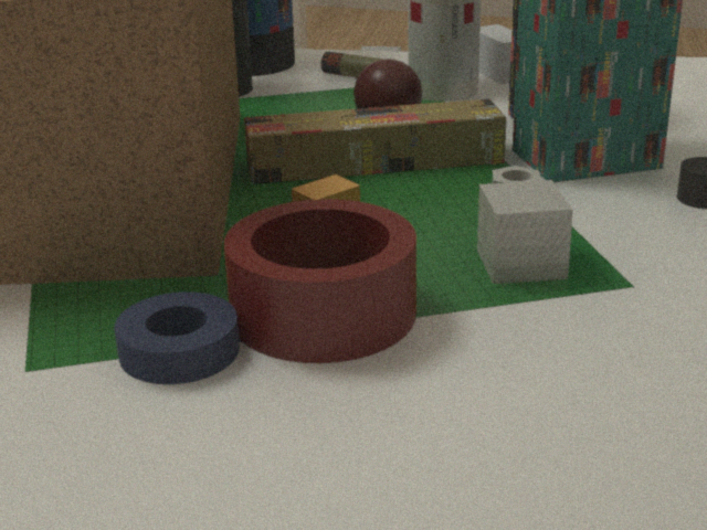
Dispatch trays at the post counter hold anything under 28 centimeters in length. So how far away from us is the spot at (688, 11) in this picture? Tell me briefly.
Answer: The depth of the spot at (688, 11) is 359.2 centimeters.
